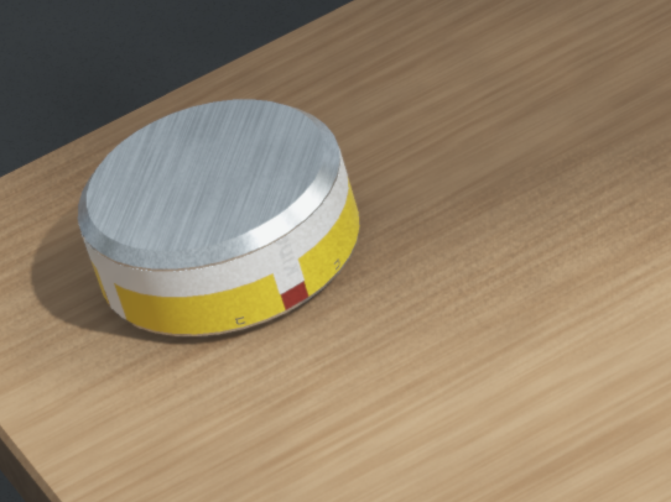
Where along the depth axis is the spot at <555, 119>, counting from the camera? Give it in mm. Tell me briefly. Close to 1242 millimetres.
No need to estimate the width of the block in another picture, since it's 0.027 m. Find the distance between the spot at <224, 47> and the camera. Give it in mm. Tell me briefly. Estimated at 2847 millimetres.
